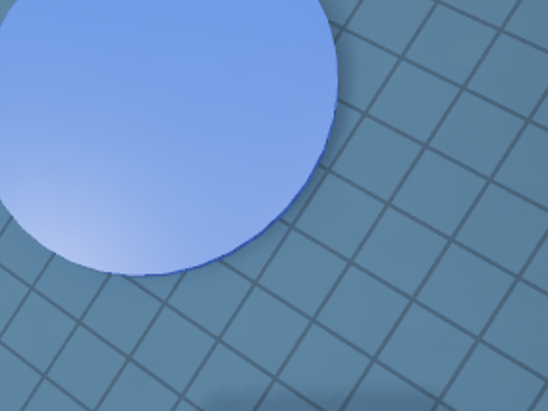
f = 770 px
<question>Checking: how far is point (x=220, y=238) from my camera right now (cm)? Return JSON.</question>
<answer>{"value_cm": 19.9}</answer>
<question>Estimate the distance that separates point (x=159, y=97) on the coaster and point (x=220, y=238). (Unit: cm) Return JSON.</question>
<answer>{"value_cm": 4.3}</answer>
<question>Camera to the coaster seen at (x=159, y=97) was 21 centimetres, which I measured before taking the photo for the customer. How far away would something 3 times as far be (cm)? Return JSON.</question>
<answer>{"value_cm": 63}</answer>
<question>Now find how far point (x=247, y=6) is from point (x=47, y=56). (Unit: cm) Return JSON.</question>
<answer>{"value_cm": 5.9}</answer>
